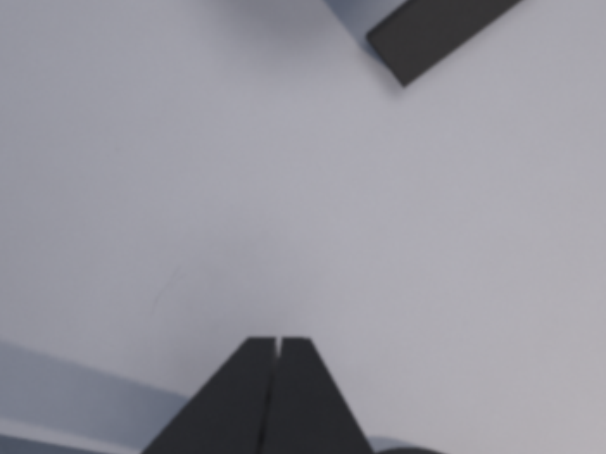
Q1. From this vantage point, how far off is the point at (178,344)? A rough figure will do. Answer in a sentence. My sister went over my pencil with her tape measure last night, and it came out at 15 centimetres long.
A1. I'd say 35 centimetres.

